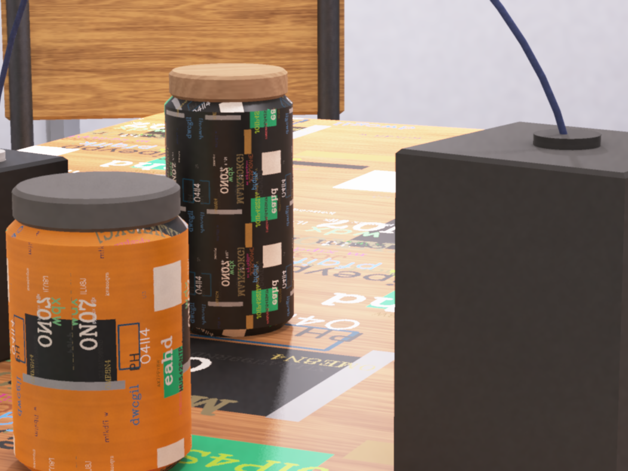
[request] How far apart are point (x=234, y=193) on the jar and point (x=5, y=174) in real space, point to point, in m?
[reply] 0.132 metres
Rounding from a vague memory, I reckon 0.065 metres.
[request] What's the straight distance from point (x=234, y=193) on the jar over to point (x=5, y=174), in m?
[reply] 0.132 metres
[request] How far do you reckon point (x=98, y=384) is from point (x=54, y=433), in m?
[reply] 0.032 metres
